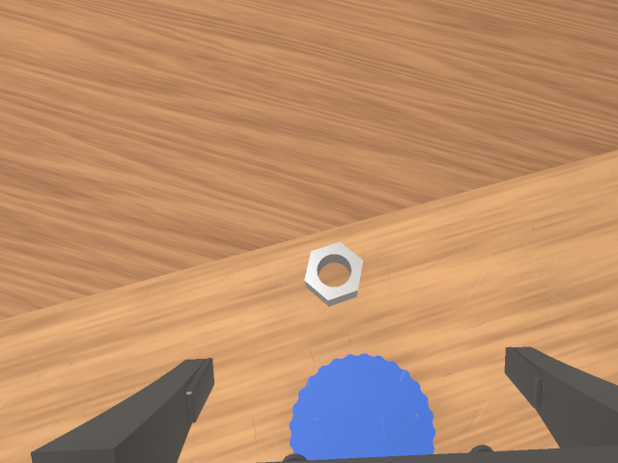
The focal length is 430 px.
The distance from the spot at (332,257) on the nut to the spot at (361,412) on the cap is 2.8 in.
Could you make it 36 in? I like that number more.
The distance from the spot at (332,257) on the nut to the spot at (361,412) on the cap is 2.8 in.
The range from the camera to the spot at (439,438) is 7.3 in.
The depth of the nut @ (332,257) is 8.3 in.
